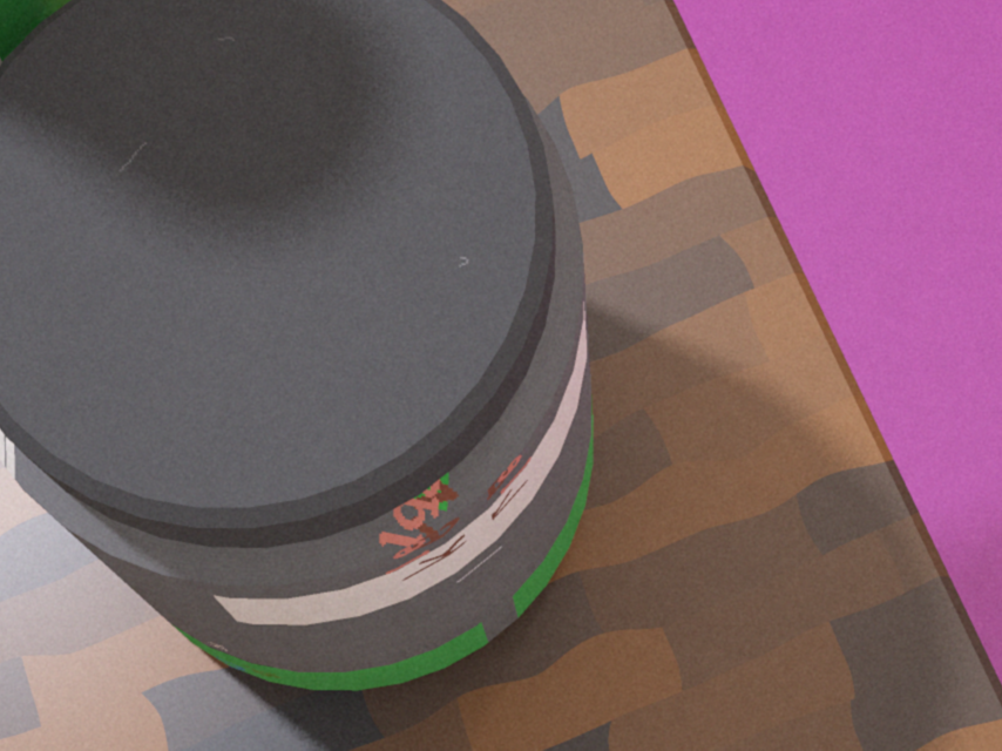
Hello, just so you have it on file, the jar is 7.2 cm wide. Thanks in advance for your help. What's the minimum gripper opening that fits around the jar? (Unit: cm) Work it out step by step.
Physical size ≈ 7.2 cm (your figure)
Answer: 7.2 cm
